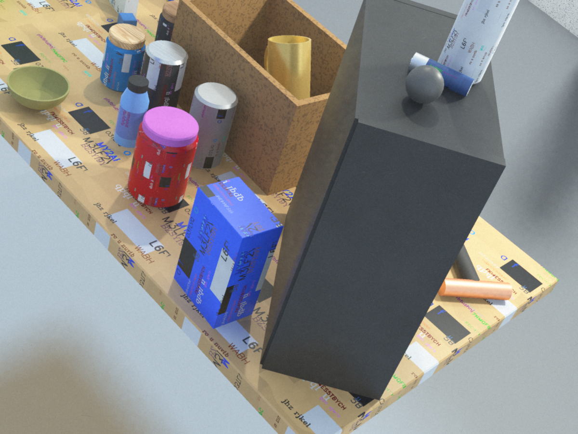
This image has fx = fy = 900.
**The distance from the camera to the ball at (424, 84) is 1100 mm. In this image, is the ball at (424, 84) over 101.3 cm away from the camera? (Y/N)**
Y

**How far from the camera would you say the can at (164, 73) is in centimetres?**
165.1 cm

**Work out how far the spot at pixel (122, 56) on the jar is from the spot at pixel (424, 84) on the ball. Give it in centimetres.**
80.2 cm

